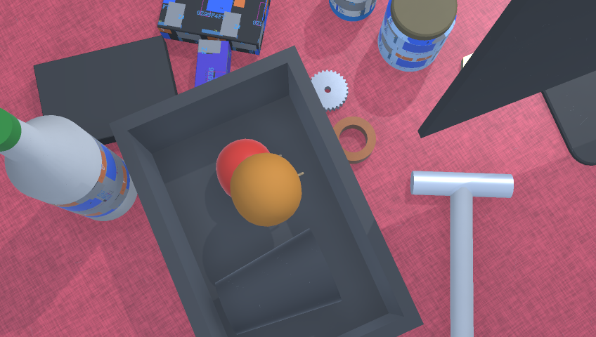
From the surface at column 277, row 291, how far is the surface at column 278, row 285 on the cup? ~0.6 cm
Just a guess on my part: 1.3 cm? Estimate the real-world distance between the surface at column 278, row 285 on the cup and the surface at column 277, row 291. ~0.6 cm
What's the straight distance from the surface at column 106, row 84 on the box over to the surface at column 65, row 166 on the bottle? ~22.3 cm
